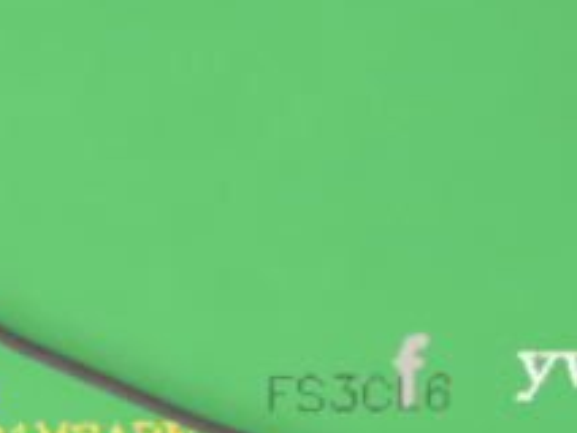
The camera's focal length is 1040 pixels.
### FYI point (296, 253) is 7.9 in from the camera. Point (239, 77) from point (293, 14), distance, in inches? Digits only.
0.6

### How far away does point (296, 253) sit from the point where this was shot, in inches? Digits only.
7.9

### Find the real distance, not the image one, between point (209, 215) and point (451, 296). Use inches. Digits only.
2

